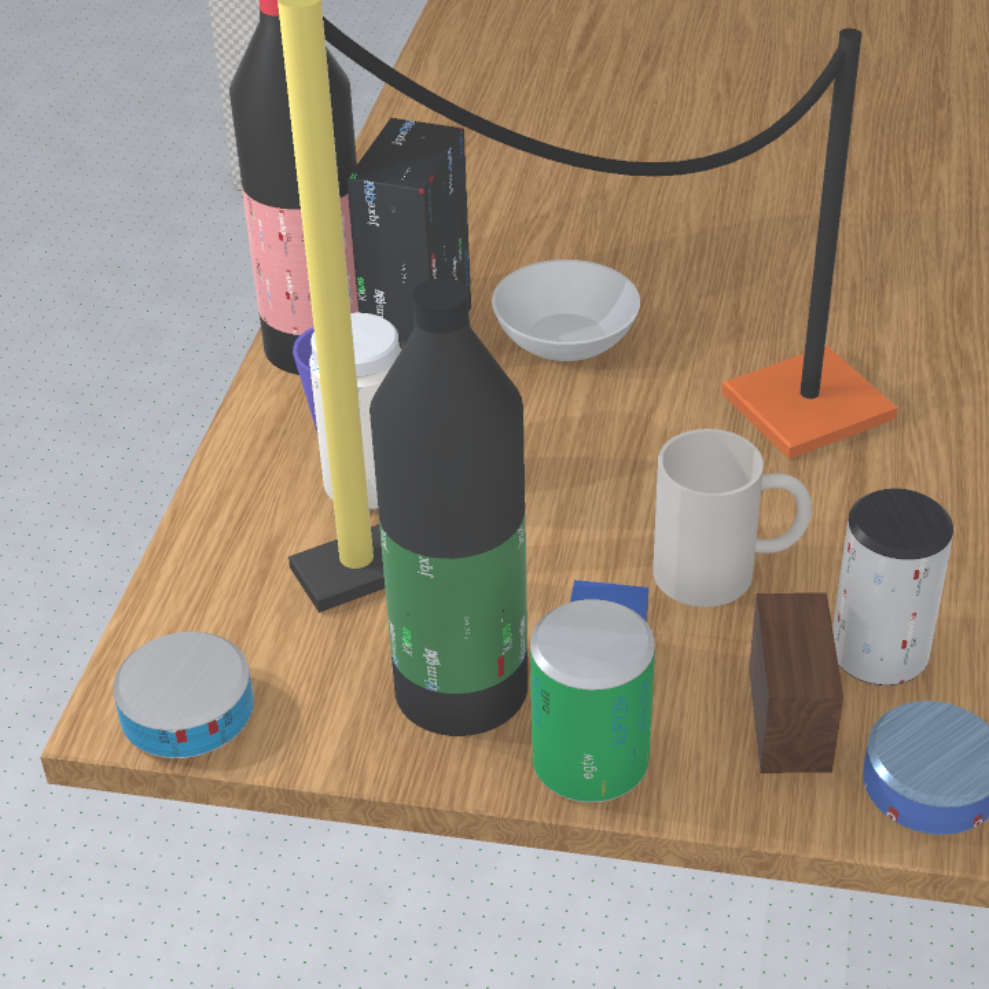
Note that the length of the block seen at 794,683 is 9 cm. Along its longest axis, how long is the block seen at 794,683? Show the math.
True size ≈ 9.0 cm (from the question)
There's nothing to calculate: the length is 9.0 cm.
